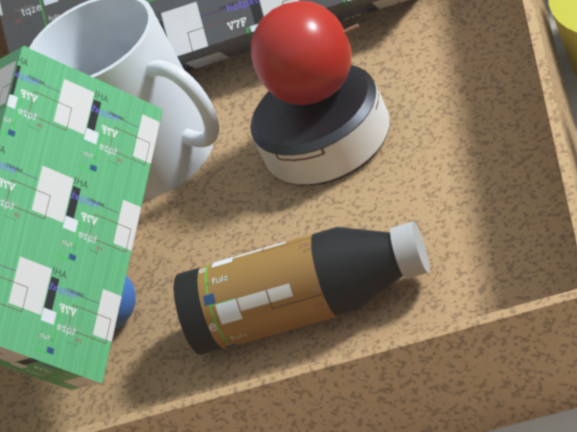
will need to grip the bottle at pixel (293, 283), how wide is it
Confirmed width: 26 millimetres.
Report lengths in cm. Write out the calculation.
Actual span ≈ 2.6 cm (from the question)
No estimate is needed, so the answer is 2.6 cm.
